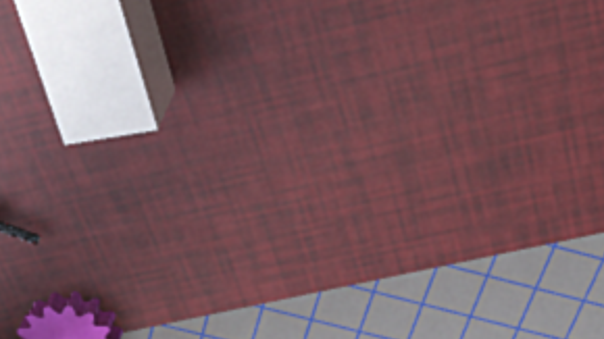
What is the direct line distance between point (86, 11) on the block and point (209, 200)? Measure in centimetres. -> 13 cm.
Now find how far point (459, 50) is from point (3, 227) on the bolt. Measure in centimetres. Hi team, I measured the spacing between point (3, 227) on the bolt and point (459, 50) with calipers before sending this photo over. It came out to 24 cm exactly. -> 24 cm.
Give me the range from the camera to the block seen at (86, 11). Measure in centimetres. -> 43 cm.
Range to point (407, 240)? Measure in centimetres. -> 52 cm.
